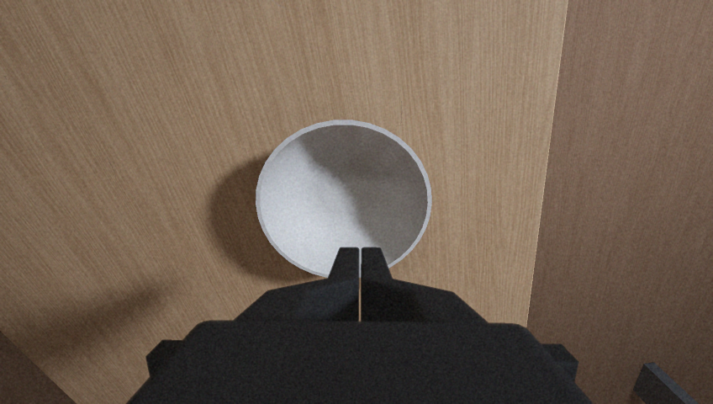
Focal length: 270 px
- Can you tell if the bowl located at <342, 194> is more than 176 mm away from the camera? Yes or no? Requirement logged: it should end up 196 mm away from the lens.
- Yes.
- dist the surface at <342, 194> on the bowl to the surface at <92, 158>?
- Looks like 205 mm.
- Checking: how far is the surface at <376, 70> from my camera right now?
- 197 mm from the camera.
